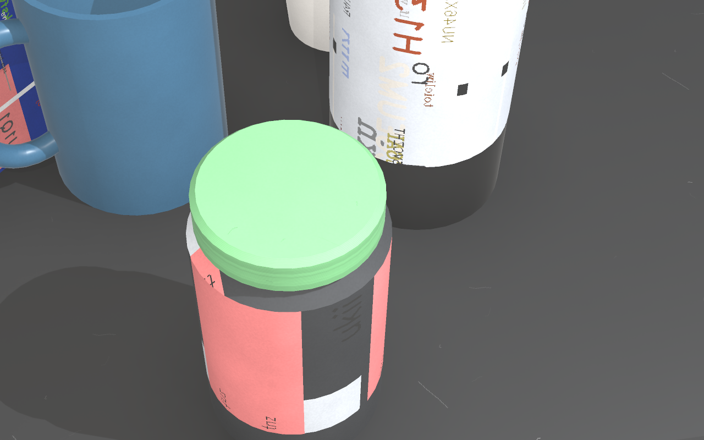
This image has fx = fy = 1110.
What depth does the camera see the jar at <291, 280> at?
0.321 meters
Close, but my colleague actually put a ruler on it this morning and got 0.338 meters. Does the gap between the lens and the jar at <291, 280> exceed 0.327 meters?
yes
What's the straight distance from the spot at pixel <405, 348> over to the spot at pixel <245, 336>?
0.116 meters
